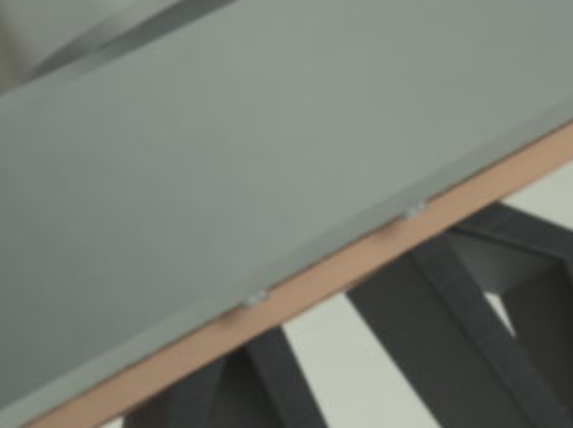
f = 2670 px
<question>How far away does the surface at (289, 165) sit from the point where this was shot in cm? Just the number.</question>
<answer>42.8</answer>
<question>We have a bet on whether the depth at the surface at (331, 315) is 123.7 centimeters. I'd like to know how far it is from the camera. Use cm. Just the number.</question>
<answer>390.8</answer>
